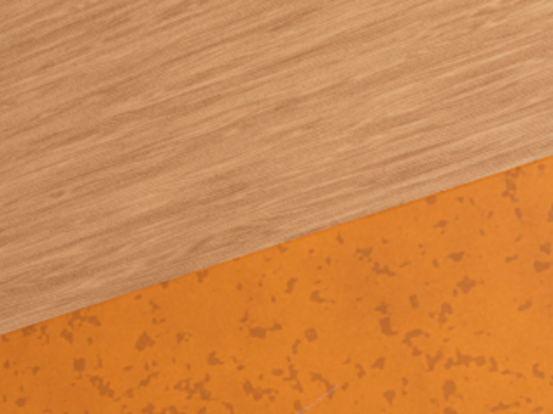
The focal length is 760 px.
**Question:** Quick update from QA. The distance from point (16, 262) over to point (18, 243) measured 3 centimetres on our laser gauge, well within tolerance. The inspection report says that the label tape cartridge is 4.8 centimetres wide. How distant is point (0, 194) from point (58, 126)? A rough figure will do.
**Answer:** Approximately 14 centimetres

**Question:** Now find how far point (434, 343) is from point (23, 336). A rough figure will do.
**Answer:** Approximately 16 centimetres

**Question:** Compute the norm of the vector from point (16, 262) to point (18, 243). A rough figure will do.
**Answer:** 3 centimetres

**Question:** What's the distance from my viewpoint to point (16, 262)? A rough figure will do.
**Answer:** Approximately 115 centimetres

